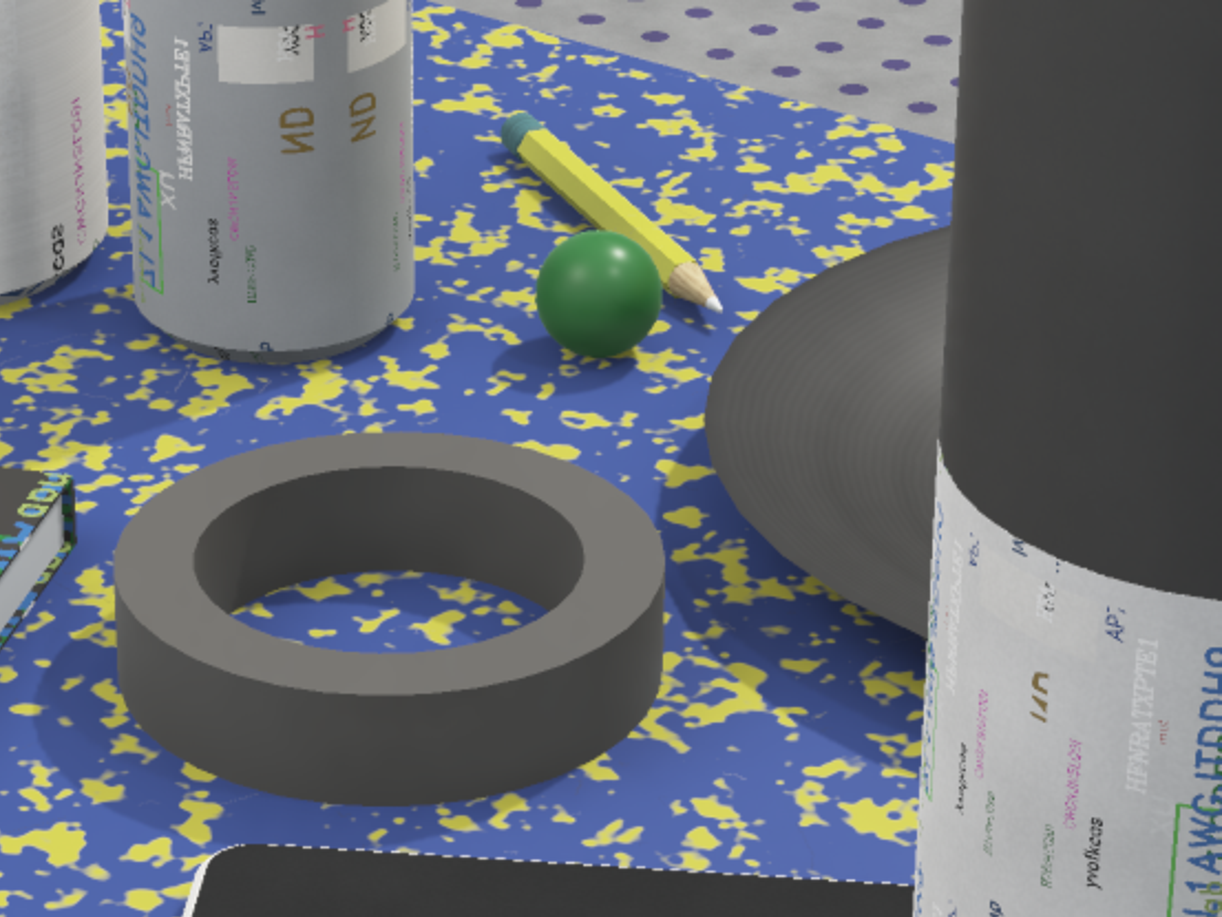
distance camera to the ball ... 996 mm
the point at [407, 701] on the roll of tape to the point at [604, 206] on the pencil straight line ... 257 mm
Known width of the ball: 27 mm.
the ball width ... 27 mm
